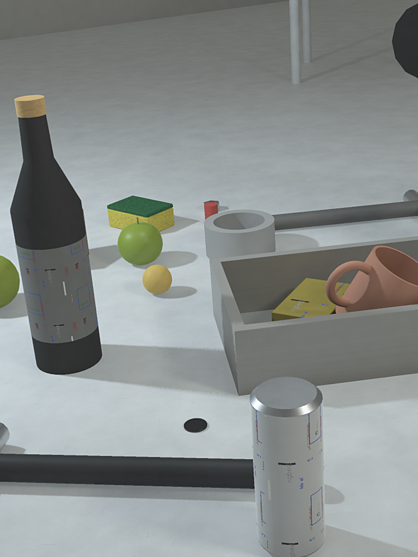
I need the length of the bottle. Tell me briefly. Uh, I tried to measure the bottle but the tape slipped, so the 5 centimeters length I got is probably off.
Probably 30.5 centimeters.
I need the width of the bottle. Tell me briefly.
7.4 centimeters or so.
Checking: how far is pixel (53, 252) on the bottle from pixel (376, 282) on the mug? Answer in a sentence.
It's about 33.9 centimeters.
